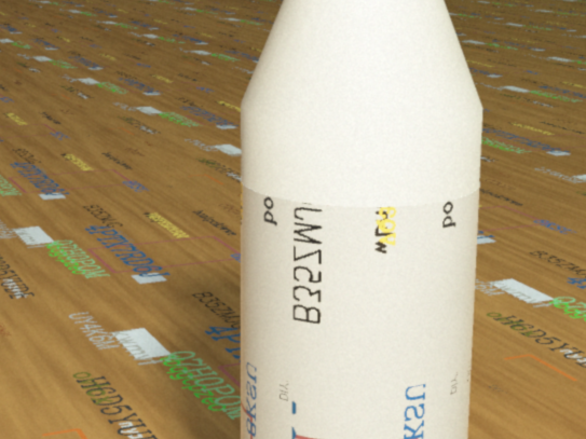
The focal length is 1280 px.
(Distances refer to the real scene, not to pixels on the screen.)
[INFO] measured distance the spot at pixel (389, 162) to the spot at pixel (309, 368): 47 mm
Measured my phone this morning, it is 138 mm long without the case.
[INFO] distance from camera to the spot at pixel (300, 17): 264 mm
